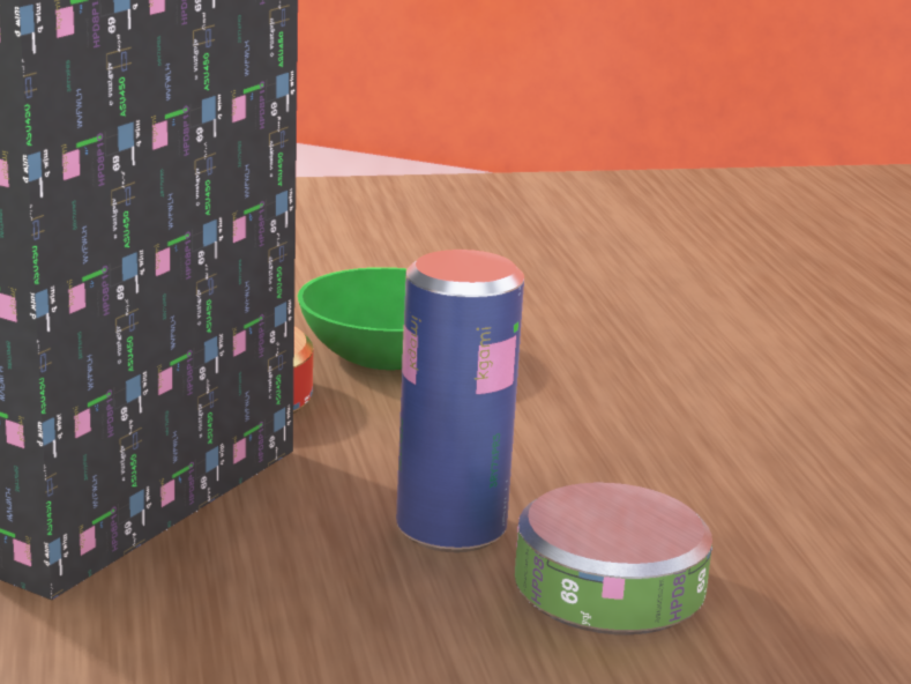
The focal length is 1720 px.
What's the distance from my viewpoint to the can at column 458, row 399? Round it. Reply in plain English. Relative to the camera, the can at column 458, row 399 sits at a depth of 77 cm.
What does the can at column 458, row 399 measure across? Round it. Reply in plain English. The physical width of the can at column 458, row 399 comes out to 5 cm.
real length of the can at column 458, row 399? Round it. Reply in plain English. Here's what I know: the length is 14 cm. Along its longest axis, the can at column 458, row 399 measures 14 cm.
